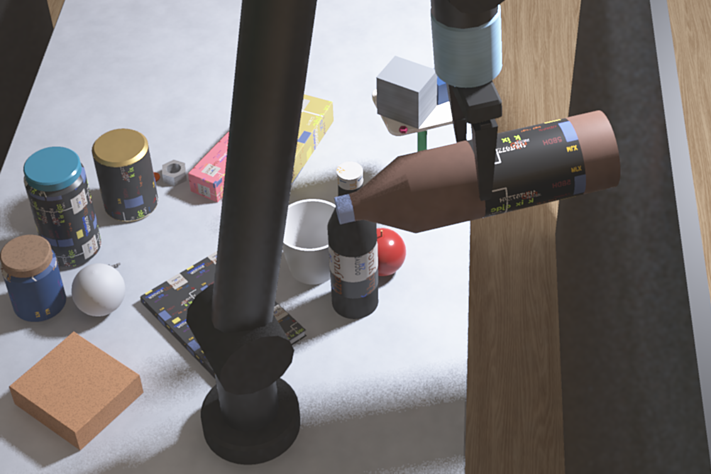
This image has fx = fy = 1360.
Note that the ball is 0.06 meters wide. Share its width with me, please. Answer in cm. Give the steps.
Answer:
Physical size: about 6.0 cm (your figure)
There's nothing to calculate: the width is 6.0 cm.
